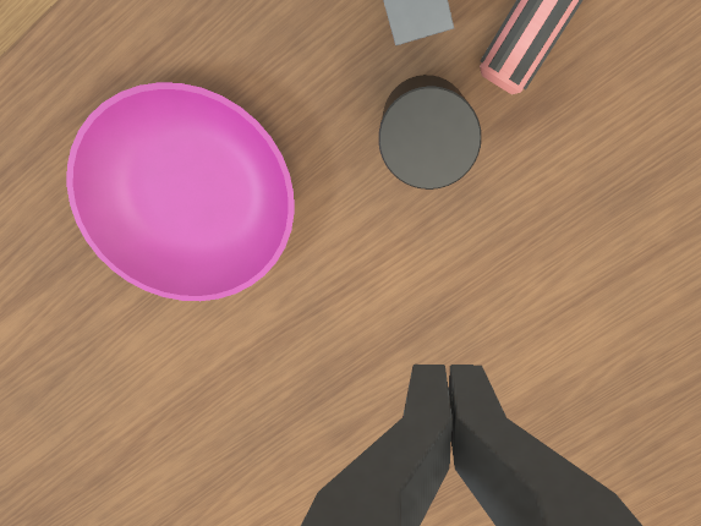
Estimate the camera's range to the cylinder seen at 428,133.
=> Approximately 251 mm.
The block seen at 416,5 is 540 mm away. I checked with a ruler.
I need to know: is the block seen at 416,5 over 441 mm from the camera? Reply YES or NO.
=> YES.
